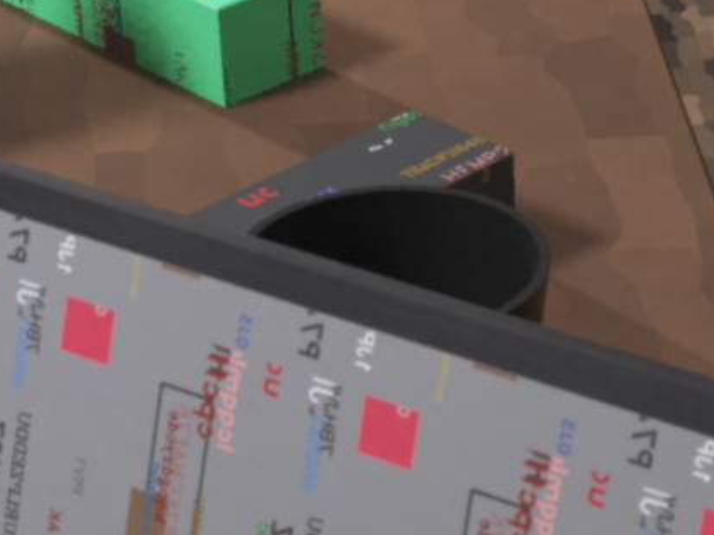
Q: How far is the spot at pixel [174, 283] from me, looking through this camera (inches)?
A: 26.9 inches
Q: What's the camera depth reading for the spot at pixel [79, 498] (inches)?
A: 27.8 inches
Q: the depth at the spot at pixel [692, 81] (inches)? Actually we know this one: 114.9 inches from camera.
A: 114.9 inches
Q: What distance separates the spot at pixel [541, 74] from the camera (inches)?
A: 43.4 inches
